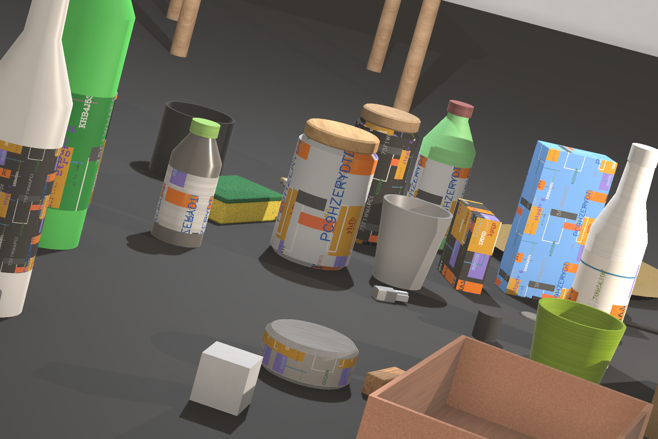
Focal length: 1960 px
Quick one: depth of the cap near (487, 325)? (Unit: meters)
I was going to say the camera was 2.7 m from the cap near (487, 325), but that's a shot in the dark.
1.99 m
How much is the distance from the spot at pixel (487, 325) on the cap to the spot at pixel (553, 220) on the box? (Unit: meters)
0.26 m
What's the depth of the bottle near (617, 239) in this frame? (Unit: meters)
1.97 m
